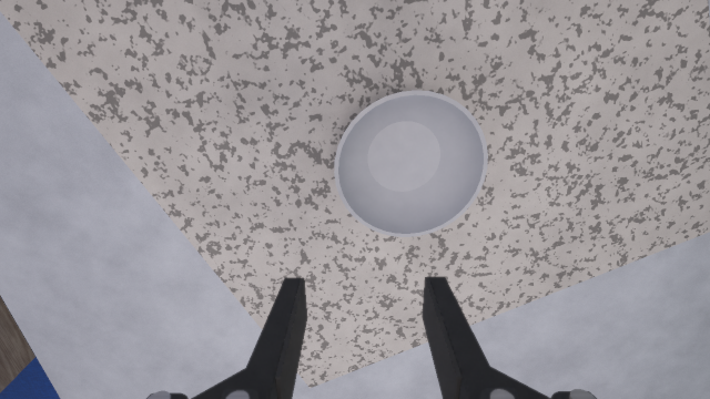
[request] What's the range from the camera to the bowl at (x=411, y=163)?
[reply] around 11 inches
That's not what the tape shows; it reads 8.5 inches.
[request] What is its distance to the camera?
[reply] 8.5 inches
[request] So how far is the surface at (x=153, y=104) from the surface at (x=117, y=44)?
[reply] around 1.3 inches
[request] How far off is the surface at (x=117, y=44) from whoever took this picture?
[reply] around 7.3 inches
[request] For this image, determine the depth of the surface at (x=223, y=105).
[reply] around 7.9 inches
